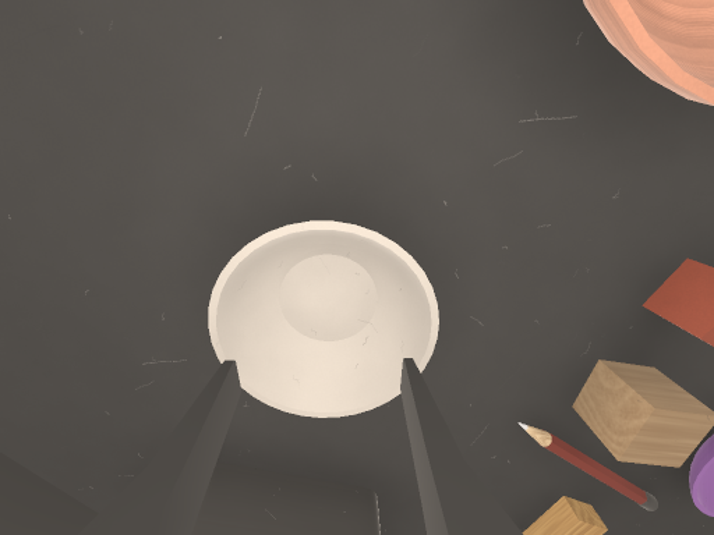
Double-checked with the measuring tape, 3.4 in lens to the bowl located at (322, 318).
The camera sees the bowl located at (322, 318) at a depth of 3.4 in.
